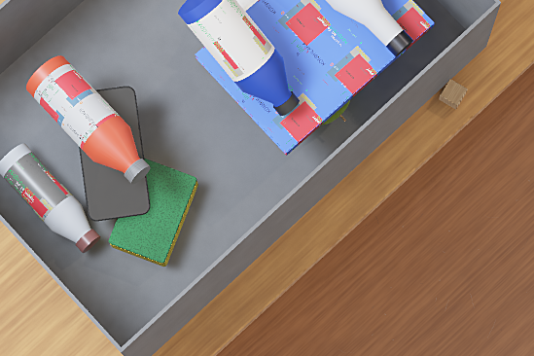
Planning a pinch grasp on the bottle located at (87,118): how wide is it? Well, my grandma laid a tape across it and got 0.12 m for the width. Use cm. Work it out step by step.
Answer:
Actual size = 12.0 cm (from the question)
Answer: 12.0 cm
